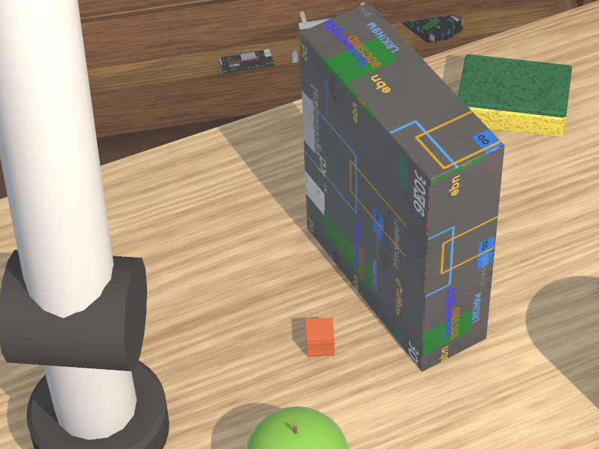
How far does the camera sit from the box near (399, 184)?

1143mm from the camera.

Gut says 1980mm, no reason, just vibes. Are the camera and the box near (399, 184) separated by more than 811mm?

yep

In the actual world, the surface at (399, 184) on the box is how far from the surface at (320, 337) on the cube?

approx 171mm

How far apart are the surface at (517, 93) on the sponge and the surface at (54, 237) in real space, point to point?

The distance is about 523mm.

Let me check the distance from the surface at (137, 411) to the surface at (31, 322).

Looks like 150mm.

